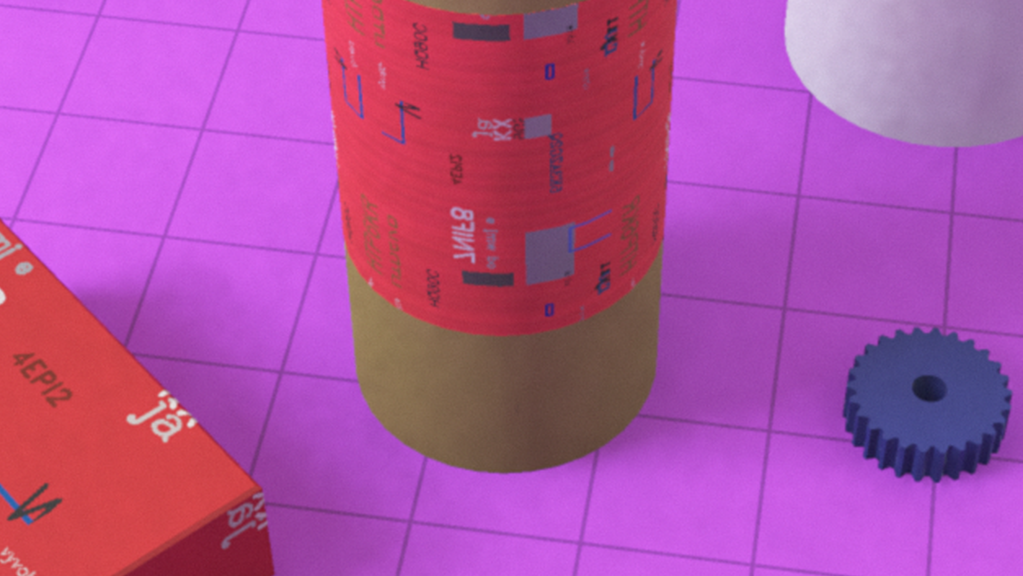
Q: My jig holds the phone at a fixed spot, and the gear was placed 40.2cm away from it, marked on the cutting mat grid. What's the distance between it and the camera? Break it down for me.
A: Depth ≈ 40.2 cm (as stated)
No estimate is needed, so the answer is 40.2 cm.
